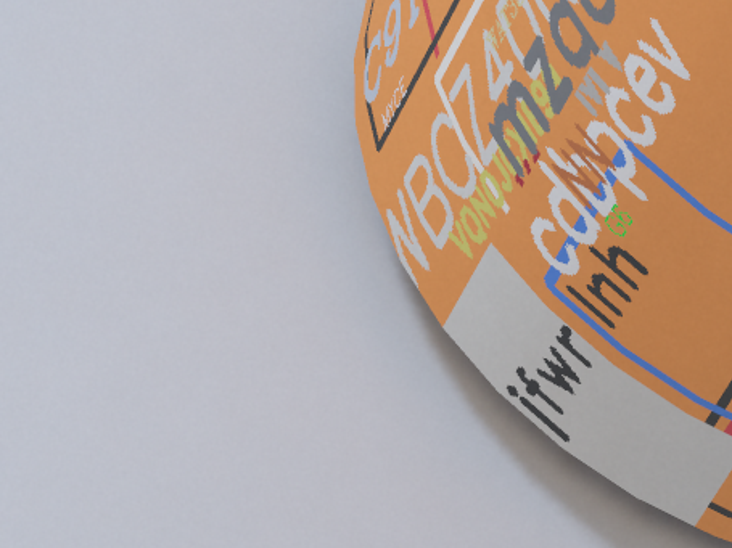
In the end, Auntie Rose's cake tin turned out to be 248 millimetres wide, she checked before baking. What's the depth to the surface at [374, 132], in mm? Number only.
501

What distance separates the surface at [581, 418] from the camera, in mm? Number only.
487

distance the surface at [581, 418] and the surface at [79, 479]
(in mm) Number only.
44

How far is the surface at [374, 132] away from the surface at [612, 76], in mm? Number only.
41

